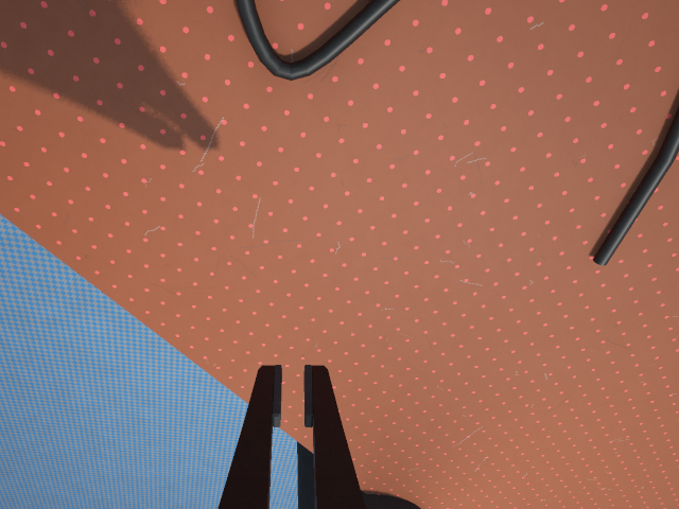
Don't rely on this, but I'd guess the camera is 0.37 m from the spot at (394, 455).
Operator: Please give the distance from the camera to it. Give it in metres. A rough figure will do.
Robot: 0.29 m
